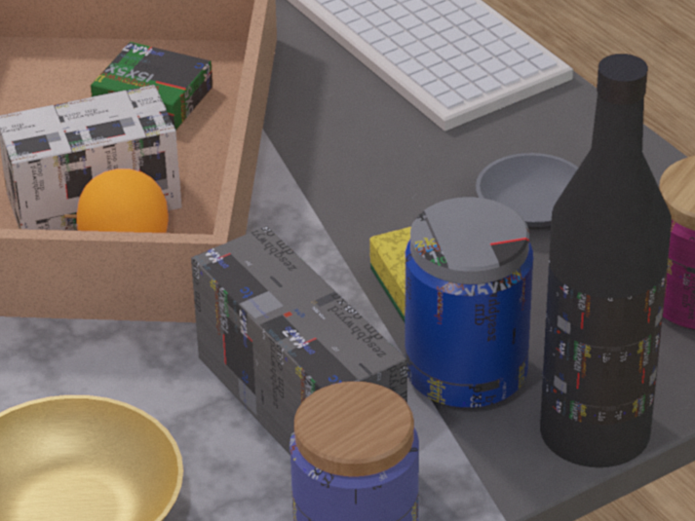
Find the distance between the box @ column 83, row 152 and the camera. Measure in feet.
5.5ft
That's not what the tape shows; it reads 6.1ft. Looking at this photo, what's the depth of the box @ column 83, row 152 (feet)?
6.1ft
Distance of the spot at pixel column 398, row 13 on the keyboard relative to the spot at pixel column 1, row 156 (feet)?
1.4ft
